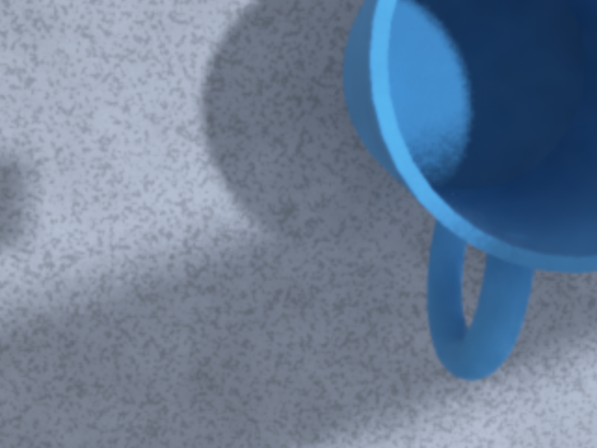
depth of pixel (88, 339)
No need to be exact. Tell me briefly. Around 25 centimeters.
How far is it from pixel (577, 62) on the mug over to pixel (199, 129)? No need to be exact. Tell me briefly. Straight line: 12 centimeters.
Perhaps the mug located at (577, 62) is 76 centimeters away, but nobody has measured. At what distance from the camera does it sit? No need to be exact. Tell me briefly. That's 22 centimeters.
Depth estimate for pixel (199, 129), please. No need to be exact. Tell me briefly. About 23 centimeters from the camera.
